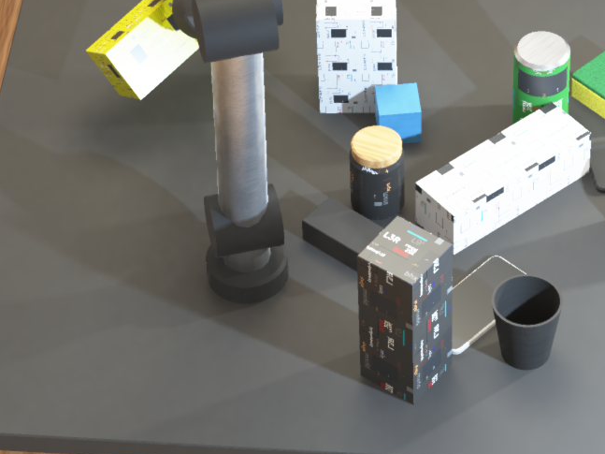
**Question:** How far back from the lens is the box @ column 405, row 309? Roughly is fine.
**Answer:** ~3.2 m

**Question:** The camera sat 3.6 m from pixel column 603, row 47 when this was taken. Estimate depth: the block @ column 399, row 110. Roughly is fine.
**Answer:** ~3.5 m

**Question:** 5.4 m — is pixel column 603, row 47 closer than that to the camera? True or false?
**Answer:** true

